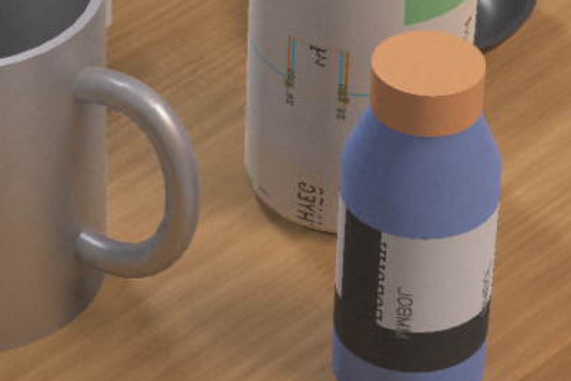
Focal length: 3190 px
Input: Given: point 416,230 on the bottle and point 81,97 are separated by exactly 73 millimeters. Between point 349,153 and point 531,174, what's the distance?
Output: approximately 100 millimeters
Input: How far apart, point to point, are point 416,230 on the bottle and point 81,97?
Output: 73 millimeters
